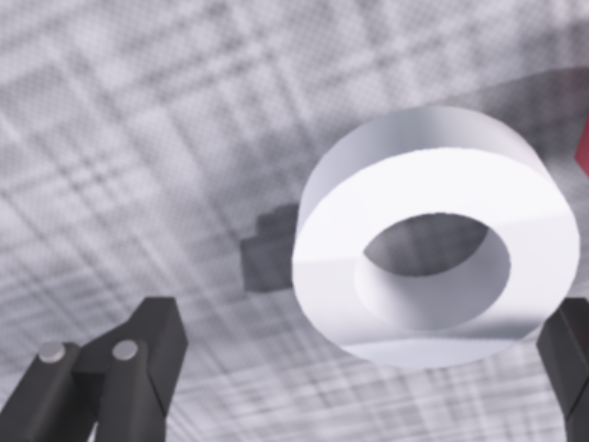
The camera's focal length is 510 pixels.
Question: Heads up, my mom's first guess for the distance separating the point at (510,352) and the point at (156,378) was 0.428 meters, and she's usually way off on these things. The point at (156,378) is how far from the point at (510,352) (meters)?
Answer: approximately 0.098 meters

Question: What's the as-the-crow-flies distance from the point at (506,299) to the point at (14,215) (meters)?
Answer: approximately 0.116 meters

